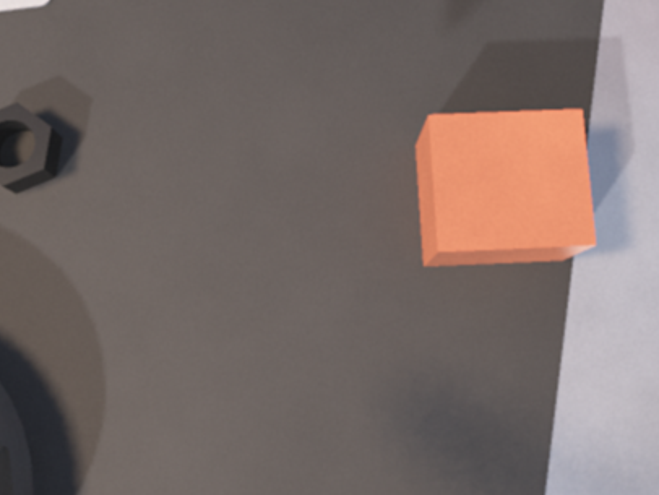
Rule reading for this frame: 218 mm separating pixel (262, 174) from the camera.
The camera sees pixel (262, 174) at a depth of 218 mm.
